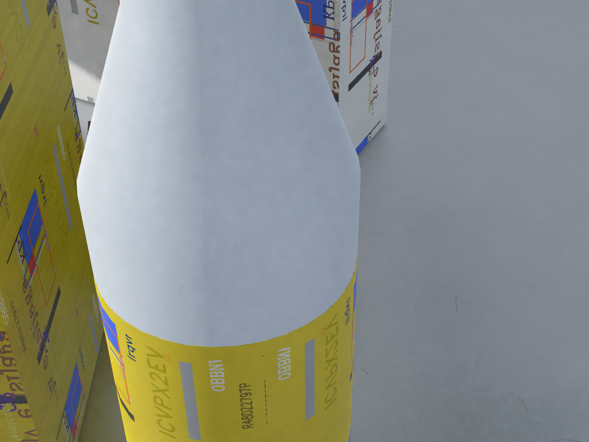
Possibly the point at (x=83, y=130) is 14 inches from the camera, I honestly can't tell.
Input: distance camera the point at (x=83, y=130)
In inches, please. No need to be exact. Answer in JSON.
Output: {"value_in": 18}
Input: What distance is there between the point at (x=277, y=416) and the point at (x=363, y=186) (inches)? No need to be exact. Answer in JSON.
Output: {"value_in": 9}
